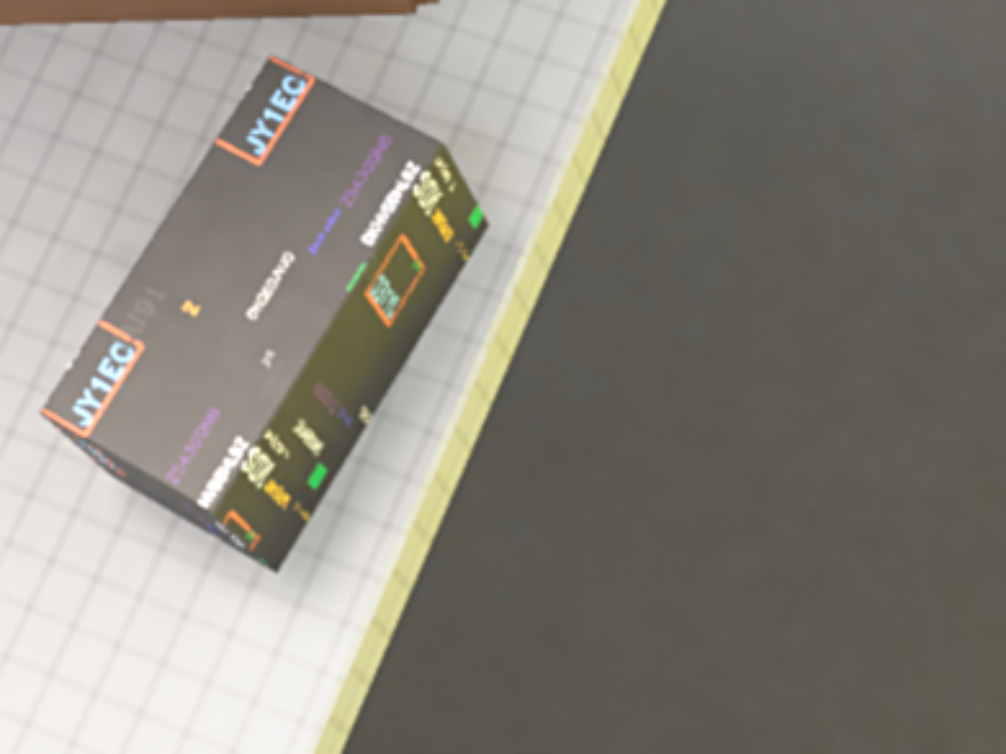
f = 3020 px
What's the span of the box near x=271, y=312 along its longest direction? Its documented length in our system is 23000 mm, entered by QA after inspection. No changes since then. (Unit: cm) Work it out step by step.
23000 mm can't be right, so I'll go by the picture.
Depth ~ 88.7 cm
Edge pixels: (154, 499), (387, 117)
Span in pixels = sqrt((387 - 154)**2 + (499 - 117)**2) = 447 px
Physical span = depth * span in pixels / focal length = 88.7 * 447 / 3020 = 13.1 cm
